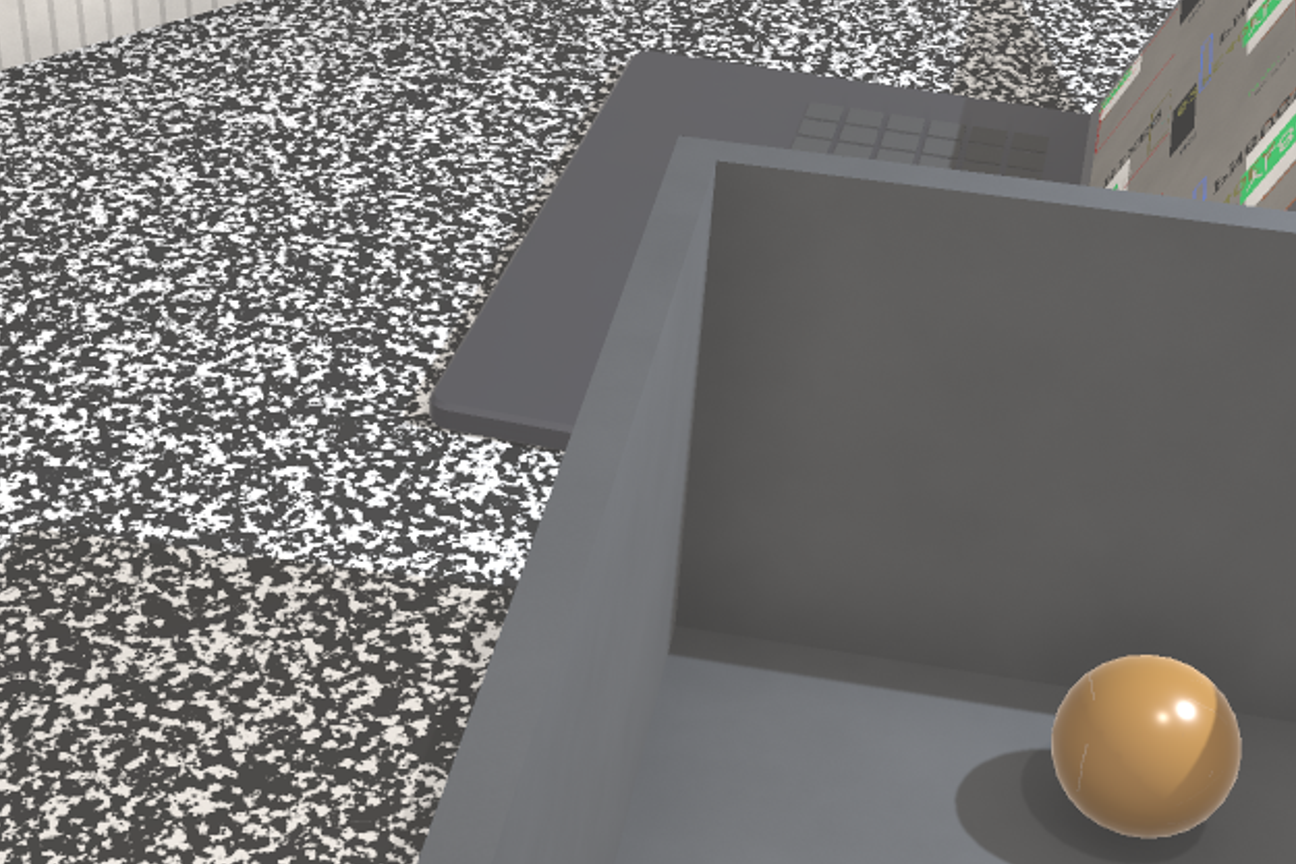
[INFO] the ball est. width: 51 mm
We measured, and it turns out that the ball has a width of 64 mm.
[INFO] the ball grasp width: 64 mm
